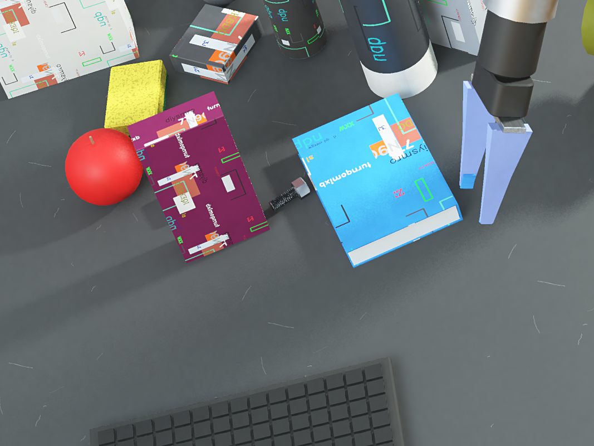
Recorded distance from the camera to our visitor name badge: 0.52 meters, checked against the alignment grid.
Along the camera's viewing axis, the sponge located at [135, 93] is 2.88 meters out.
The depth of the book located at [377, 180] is 2.71 meters.
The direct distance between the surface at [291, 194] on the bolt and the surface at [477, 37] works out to 0.26 meters.
